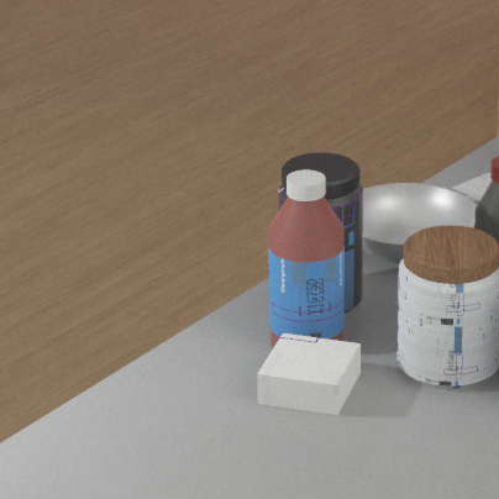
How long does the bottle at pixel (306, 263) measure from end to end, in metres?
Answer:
0.13 m
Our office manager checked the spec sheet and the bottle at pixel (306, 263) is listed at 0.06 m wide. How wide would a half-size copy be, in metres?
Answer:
0.03 m
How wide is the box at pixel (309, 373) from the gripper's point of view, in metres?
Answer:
0.08 m
